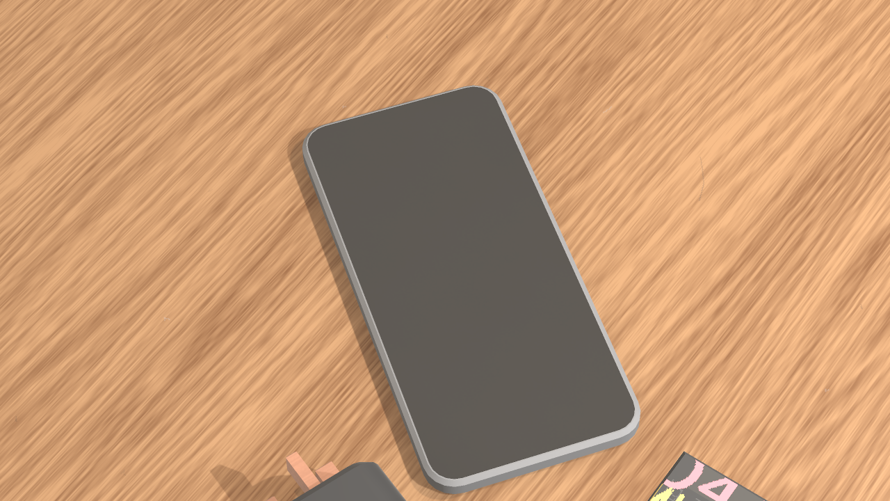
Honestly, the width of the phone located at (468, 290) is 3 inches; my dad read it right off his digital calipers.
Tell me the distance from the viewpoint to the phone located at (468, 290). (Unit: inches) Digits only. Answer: 30.2
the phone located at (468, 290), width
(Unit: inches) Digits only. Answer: 3
